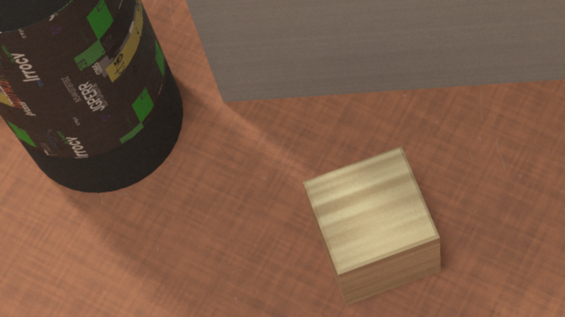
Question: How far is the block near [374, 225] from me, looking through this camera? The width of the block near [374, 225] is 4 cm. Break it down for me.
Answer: Physical size ≈ 4.0 cm (given)
Opposite edges: (323, 244), (426, 206)
Size in pixels = √((426 − 323)² + (244 − 206)²) = 110 px
Focal length ≈ 1310 px
Depth = focal length × physical size / size in pixels = 1310 × 4.0 / 110 = 47.6 cm
